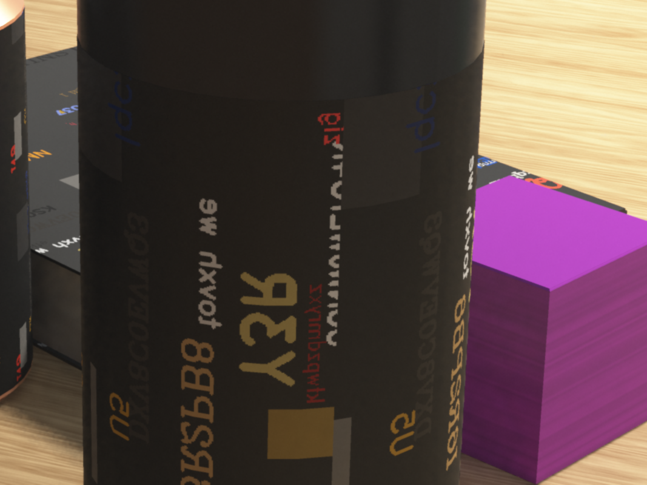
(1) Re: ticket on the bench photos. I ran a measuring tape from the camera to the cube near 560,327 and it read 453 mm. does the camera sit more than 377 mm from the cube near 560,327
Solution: Yes.
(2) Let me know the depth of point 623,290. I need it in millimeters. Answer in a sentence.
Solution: Point 623,290 is at a depth of 467 mm.
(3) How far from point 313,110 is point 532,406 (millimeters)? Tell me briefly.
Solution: Straight-line distance, point 532,406 to point 313,110: 156 mm.
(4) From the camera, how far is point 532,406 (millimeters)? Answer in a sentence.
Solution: Seen from the camera, point 532,406 lies at a depth of 458 mm.
